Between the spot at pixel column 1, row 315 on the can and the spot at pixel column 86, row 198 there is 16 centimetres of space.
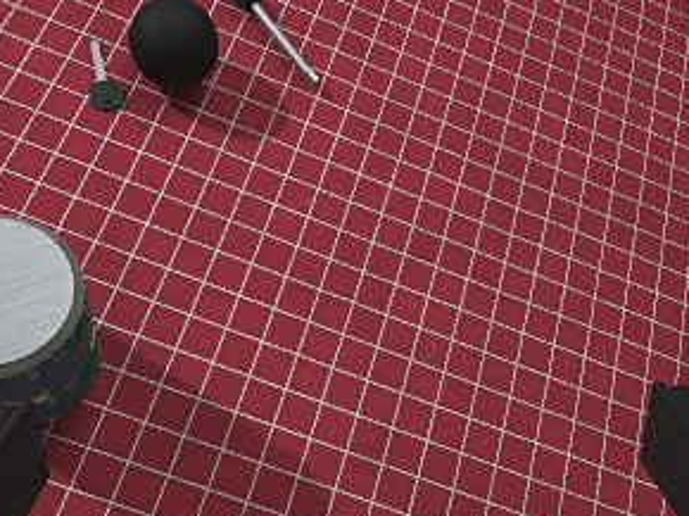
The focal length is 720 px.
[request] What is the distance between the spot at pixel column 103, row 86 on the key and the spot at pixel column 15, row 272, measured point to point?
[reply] 20.7 centimetres
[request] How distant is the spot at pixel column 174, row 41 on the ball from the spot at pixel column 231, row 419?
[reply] 22.9 centimetres
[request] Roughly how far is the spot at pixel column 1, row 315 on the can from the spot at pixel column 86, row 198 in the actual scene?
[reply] 16 centimetres
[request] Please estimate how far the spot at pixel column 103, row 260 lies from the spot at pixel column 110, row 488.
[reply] 13.4 centimetres
